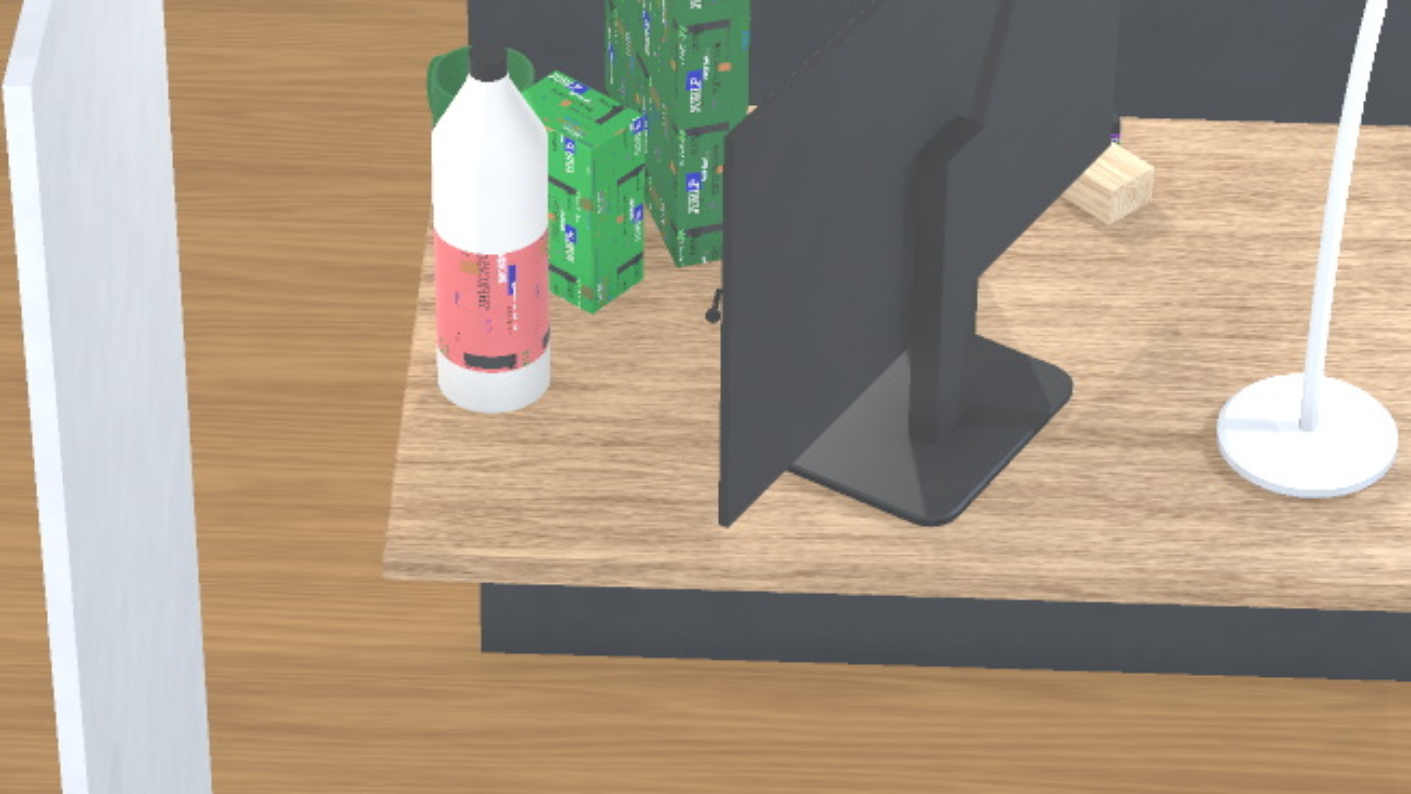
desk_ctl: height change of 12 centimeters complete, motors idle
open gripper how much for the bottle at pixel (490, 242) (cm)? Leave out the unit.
9
